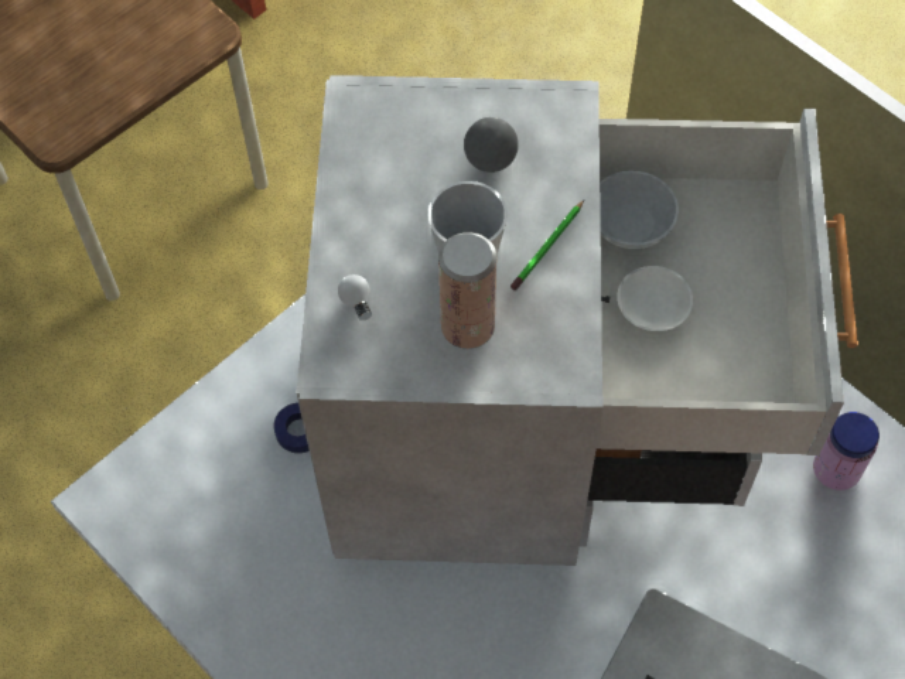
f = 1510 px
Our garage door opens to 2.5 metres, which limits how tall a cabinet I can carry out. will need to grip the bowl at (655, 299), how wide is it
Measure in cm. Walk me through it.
Distance from the camera ≈ 164.4 cm
Edge pixels: (617, 298), (692, 298)
Apparent span = 692 − 617 = 75 px
True span = distance from the camera × apparent span ÷ focal length = 164.4 × 75 ÷ 1510 = 8.2 cm
